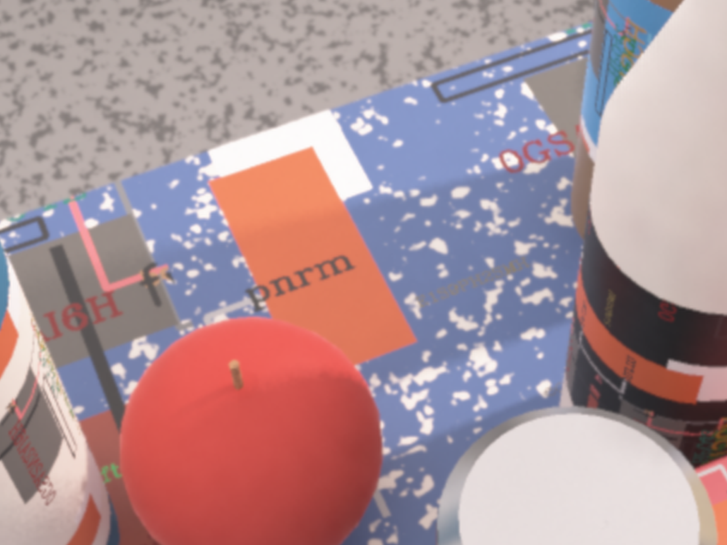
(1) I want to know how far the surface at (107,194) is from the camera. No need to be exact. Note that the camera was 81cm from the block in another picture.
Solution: 49cm
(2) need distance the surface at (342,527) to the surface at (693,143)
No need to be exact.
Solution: 15cm
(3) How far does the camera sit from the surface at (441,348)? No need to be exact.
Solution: 44cm
